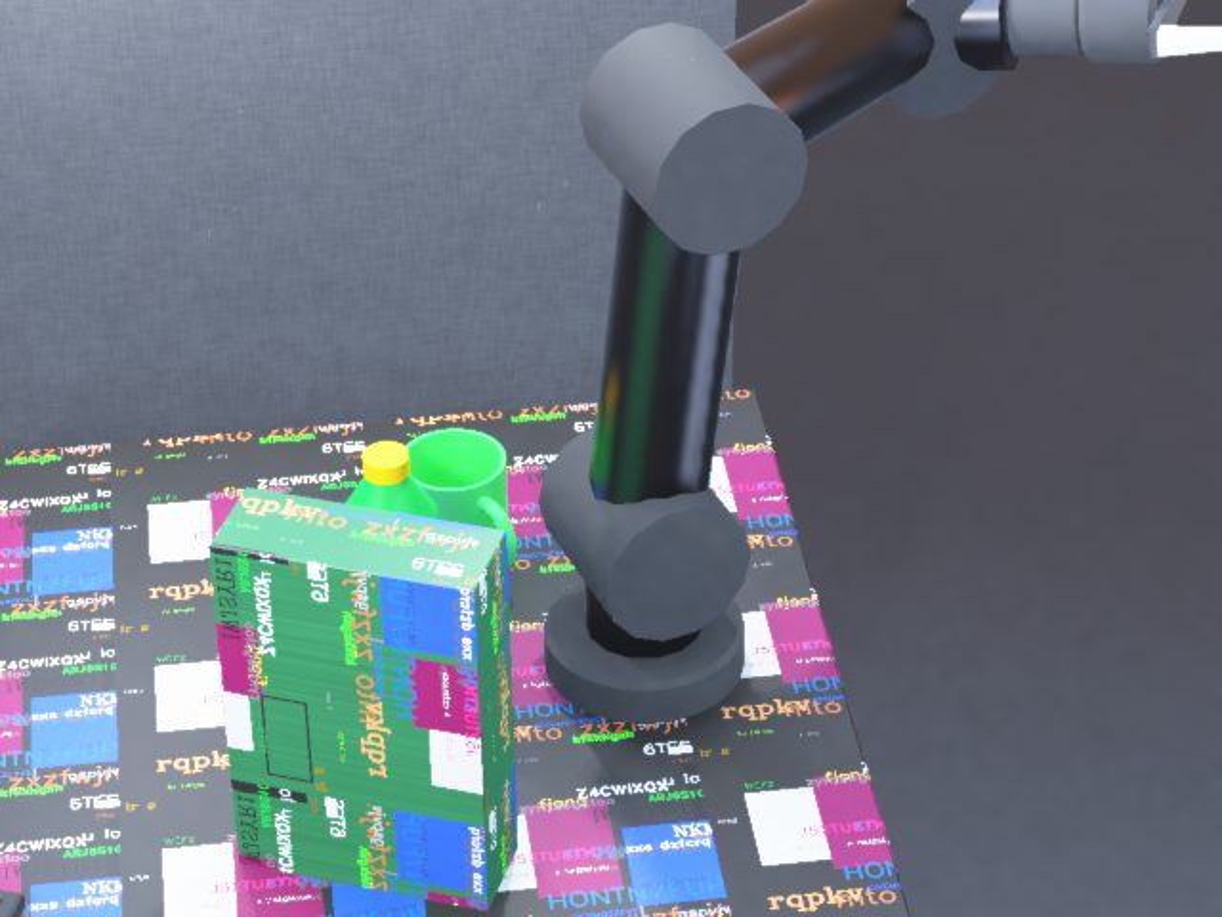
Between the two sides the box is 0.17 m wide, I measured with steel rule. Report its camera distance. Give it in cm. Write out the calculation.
Real size ≈ 17.0 cm (as stated)
Opposite edges: (224, 704), (510, 694)
Size in pixels = √((510 − 224)² + (704 − 694)²) = 286 px
Focal length ≈ 3510 px
Depth = focal length × real size ÷ size in pixels = 3510 × 17.0 ÷ 286 = 208.6 cm
